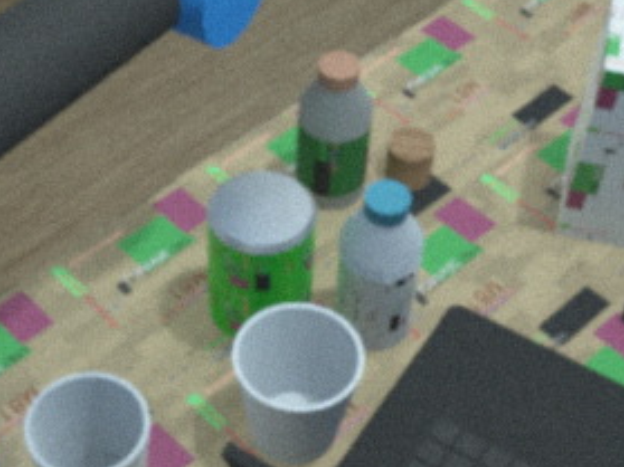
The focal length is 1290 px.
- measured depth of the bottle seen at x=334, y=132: 937 mm
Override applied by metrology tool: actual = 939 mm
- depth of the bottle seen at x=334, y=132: 939 mm
